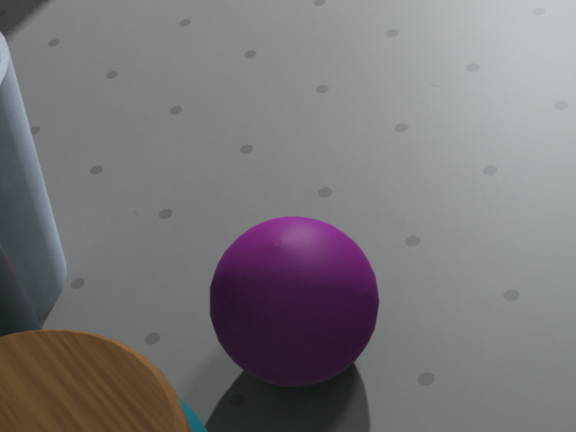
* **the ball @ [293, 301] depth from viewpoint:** 39 cm.
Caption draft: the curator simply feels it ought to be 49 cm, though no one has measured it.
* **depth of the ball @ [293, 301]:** 39 cm.
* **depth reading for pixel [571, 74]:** 51 cm.
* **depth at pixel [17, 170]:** 43 cm.
